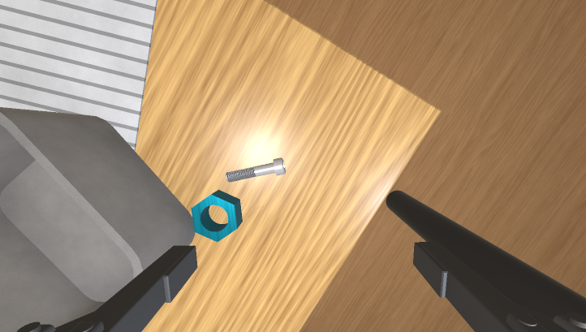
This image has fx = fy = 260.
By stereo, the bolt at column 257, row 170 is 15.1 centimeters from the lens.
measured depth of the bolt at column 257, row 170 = 15.1 centimeters
